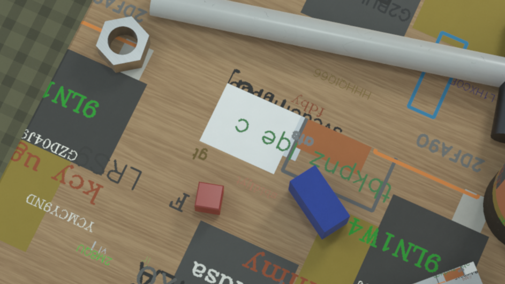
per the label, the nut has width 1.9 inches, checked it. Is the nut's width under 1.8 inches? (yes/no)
No
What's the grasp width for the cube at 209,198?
About 0.9 inches
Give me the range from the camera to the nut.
About 47.3 inches
